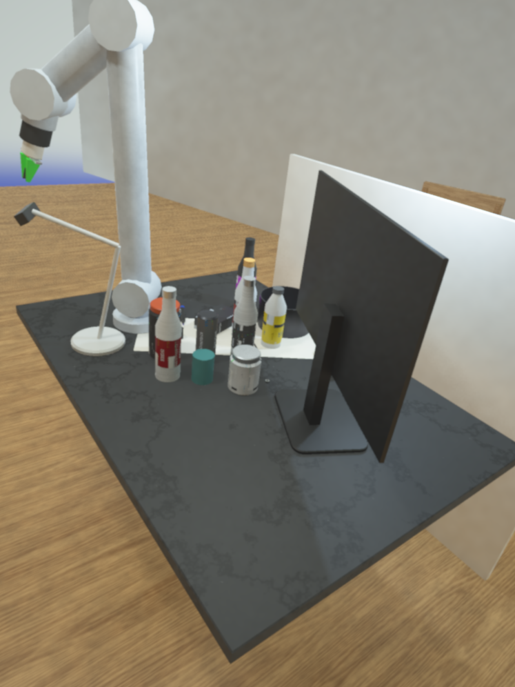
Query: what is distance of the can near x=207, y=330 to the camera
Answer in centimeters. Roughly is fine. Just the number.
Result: 120
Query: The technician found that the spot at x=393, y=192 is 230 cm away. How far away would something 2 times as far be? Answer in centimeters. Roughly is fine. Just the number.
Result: 460
